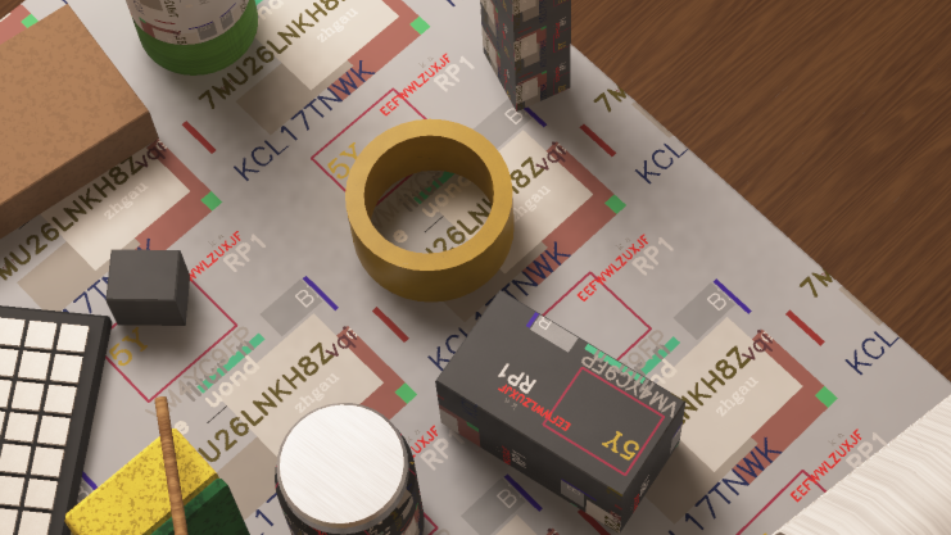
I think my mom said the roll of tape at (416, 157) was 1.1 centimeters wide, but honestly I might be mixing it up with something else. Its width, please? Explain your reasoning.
Distance ≈ 130.2 cm
Edge pixels: (348, 214), (513, 207)
Size in the image = √((513 − 348)² + (214 − 207)²) = 165 px
Focal length ≈ 2240 px
Real size = distance × size in the image / focal length = 130.2 × 165 / 2240 = 9.6 cm
